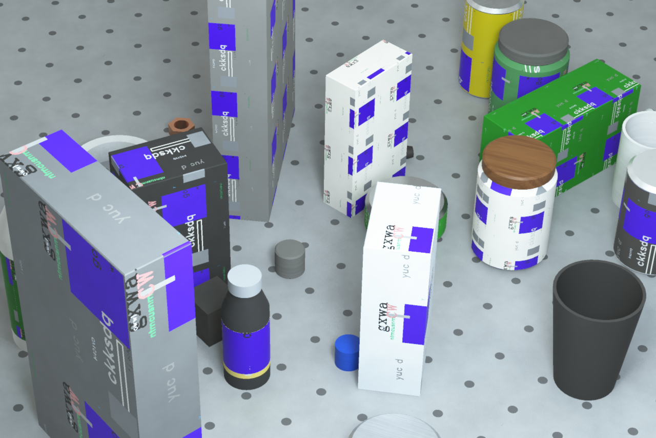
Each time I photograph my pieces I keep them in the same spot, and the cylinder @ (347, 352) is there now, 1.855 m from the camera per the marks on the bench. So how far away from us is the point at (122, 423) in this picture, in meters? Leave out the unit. 1.575
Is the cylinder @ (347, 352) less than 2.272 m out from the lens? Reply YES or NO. YES
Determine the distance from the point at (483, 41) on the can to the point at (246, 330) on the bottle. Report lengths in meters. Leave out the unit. 0.685
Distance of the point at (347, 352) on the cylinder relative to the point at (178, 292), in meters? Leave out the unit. 0.426
